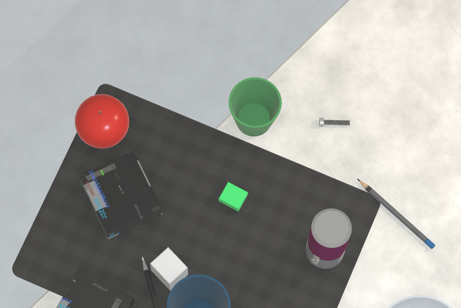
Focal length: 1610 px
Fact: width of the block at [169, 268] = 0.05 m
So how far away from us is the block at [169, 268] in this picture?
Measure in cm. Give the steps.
Physical size = 5.0 cm, as given
Opposite edges: (157, 256), (179, 280)
Size in the image = √((179 - 157)² + (280 - 256)²) = 33 px
Depth = focal length · physical size / size in the image = 1610 · 5.0 / 33 = 243.9 cm
